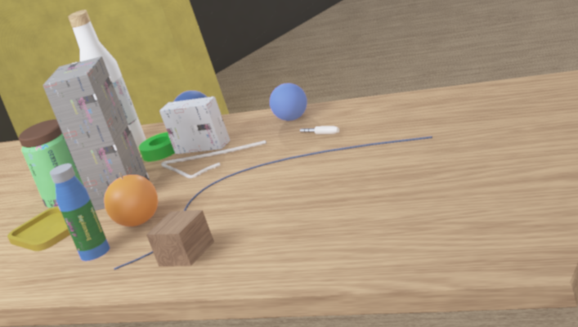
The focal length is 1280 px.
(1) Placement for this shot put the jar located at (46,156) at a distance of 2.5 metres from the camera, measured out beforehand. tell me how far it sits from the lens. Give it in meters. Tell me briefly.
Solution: From what you told me, 2.5 metres.
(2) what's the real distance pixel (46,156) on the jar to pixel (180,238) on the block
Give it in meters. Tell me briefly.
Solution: I get 0.51 metres.
